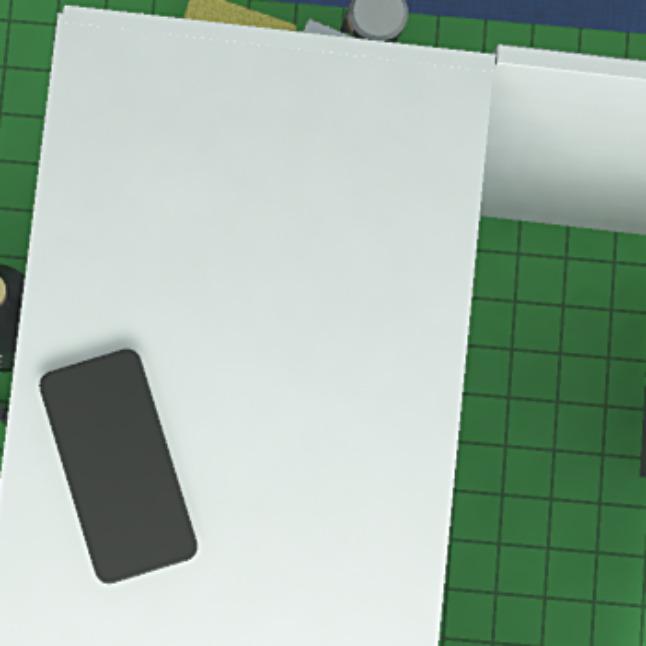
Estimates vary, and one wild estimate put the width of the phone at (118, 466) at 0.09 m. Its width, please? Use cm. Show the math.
Distance ≈ 165.9 cm
Edges: (66, 482), (168, 450)
Span in pixels = √((168 − 66)² + (482 − 450)²) = 107 px
Focal length ≈ 2470 px
Physical span = distance × span in pixels / focal length = 165.9 × 107 / 2470 = 7.2 cm
